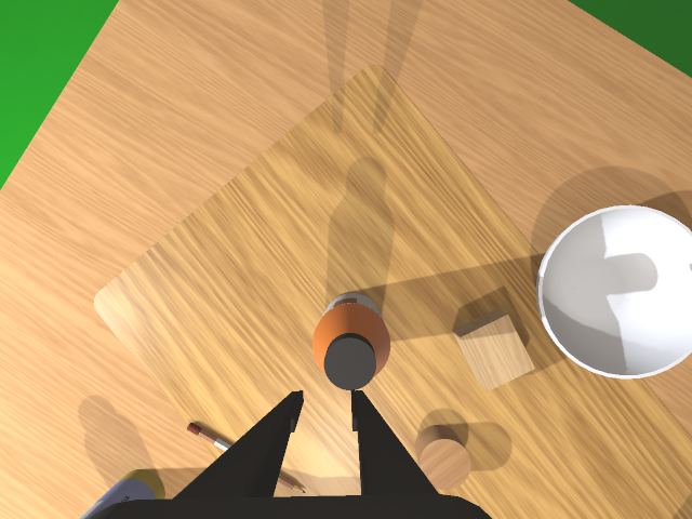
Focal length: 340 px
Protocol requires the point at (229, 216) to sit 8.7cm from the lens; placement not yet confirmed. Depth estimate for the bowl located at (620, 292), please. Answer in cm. ~32.2cm
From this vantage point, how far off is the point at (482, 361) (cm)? ~30.2cm
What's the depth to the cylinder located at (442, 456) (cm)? ~30.6cm
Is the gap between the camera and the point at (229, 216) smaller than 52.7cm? yep
